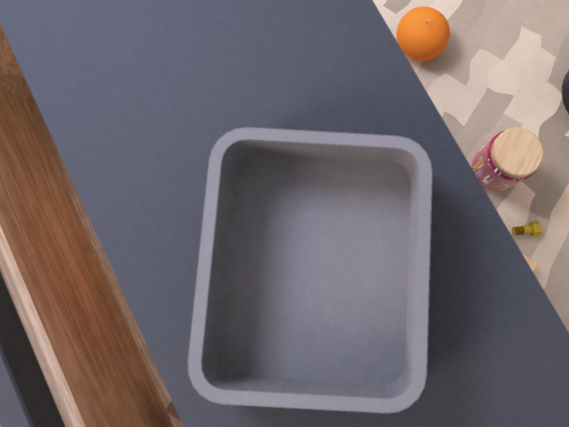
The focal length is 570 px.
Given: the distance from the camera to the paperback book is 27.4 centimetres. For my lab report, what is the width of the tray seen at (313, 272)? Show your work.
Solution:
Distance from the camera ≈ 21.0 cm
Edges: (198, 263), (428, 276)
Size in pixels = √((428 - 198)² + (276 - 263)²) = 230 px
True size = distance from the camera · size in pixels / focal length = 21.0 · 230 / 570 = 8.5 cm
